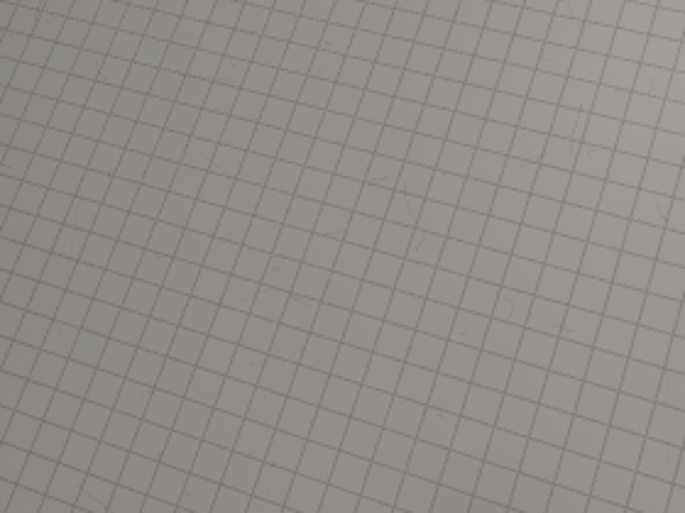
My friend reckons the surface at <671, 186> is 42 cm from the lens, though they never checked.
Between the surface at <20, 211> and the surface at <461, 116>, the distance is 19 cm.
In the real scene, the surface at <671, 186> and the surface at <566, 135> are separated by 4 cm, point to point.
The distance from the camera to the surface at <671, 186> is 34 cm.
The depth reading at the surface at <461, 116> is 36 cm.
